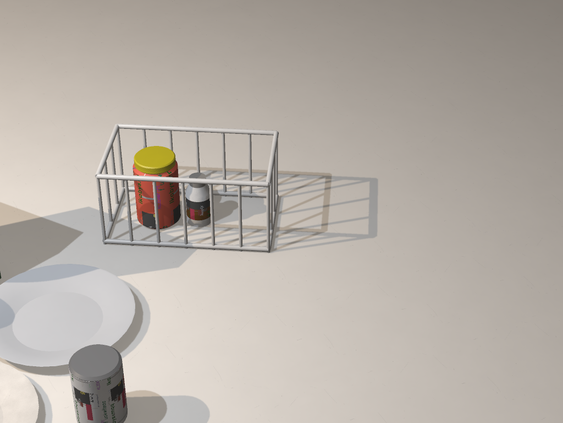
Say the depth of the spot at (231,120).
2.28m
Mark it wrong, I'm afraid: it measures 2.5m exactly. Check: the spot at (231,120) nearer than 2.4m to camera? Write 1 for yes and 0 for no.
0
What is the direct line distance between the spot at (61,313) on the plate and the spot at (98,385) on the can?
0.32m
